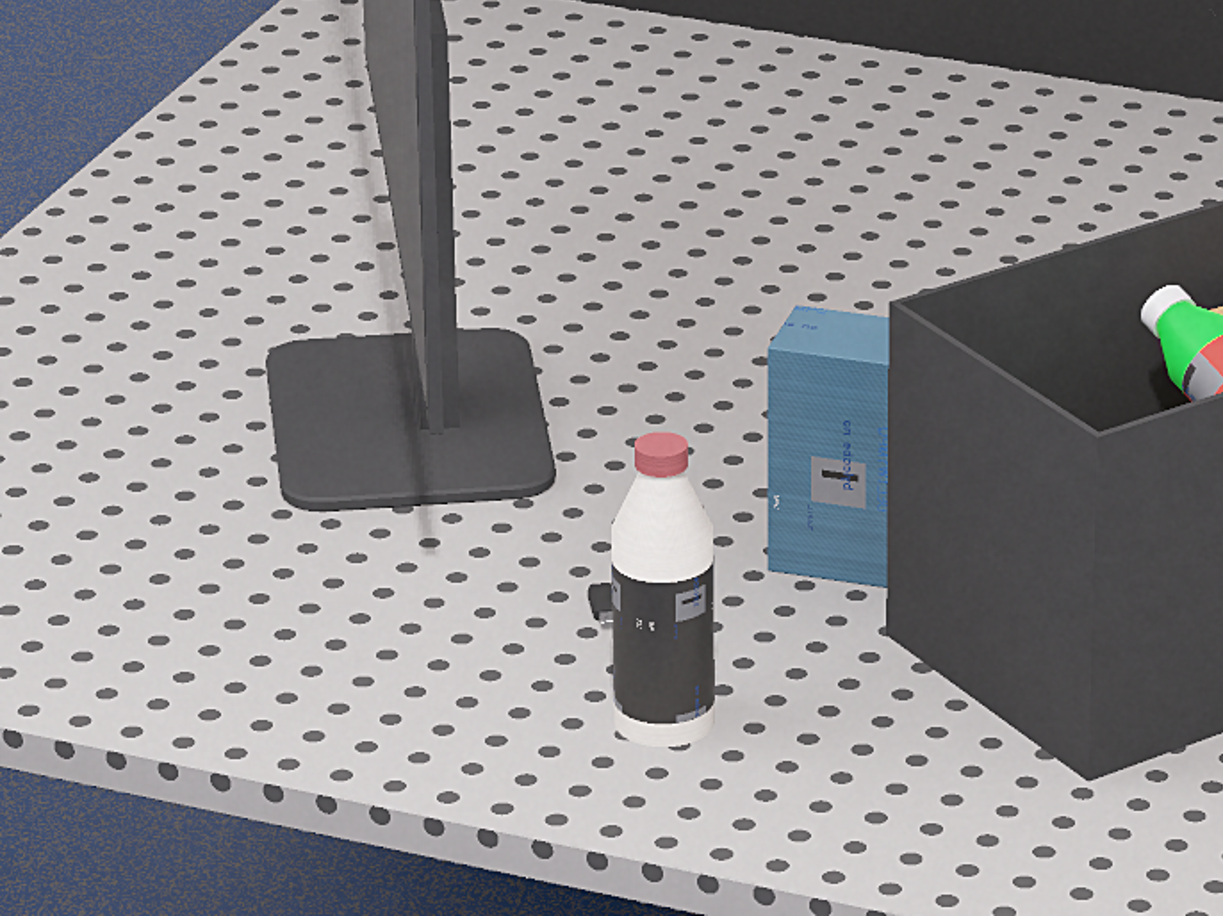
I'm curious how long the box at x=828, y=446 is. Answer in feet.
0.5 feet.
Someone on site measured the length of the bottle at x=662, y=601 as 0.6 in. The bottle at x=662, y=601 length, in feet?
I think there's been a mix-up: it looks like 0.6 feet, not 0.6 in.
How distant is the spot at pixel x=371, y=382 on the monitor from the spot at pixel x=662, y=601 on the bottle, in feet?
1.6 feet.
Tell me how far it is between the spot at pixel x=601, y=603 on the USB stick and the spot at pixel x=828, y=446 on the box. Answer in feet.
0.5 feet.
